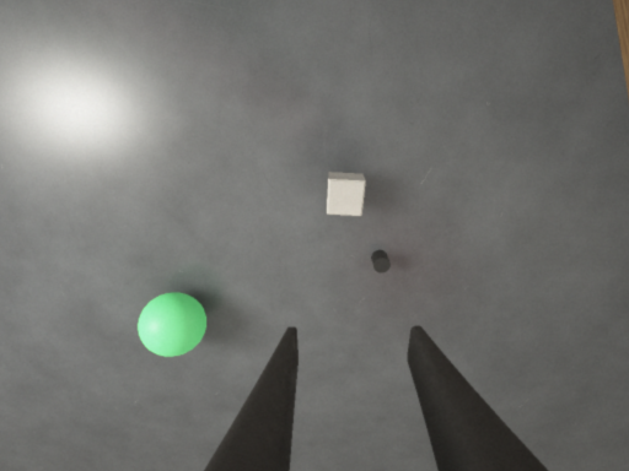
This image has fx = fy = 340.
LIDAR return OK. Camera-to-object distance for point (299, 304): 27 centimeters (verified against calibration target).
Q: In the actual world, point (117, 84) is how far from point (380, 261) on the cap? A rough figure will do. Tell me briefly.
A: 20 centimeters
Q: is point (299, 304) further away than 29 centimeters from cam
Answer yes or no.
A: no
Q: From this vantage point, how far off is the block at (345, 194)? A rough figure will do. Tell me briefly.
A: 21 centimeters.
